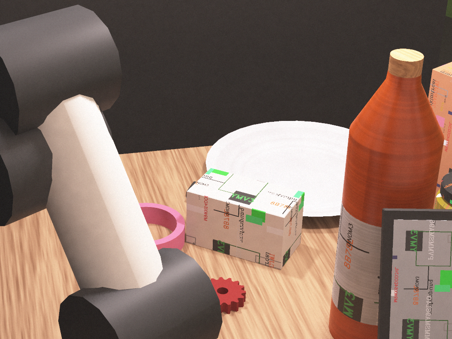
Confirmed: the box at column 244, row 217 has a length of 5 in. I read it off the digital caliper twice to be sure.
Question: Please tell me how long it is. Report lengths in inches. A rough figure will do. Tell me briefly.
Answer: 5 in, as you mentioned.

